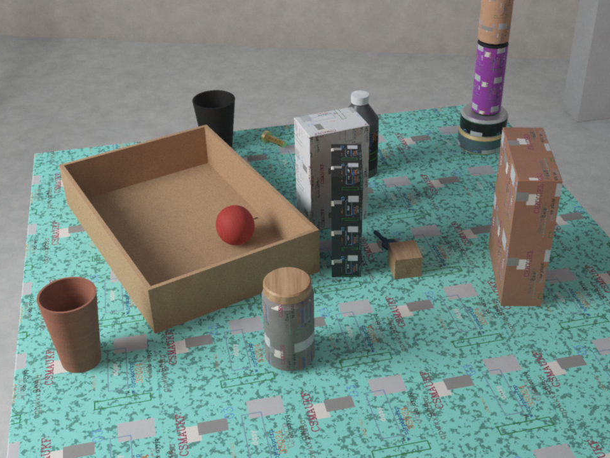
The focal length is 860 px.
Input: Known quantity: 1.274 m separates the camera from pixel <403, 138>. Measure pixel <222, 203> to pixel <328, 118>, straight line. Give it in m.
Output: 0.194
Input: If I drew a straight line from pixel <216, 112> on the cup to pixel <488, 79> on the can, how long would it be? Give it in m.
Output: 0.38
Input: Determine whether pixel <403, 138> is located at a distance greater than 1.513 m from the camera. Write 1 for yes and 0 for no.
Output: 0
